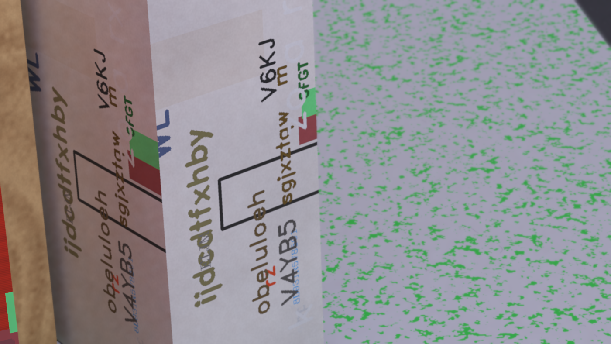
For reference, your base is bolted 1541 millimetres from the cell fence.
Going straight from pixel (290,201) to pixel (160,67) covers 82 millimetres.
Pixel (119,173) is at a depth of 613 millimetres.
